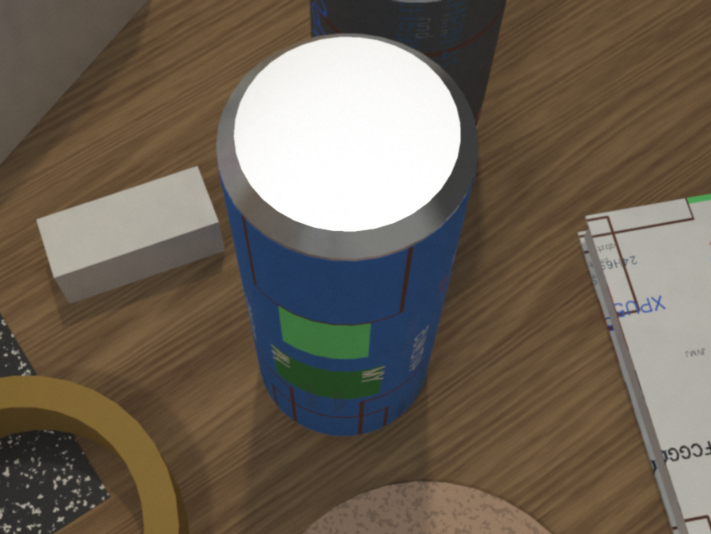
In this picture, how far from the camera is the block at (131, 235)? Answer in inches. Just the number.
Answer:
13
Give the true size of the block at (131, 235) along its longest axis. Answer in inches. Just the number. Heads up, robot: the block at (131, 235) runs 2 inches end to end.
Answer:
2
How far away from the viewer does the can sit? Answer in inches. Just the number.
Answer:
7
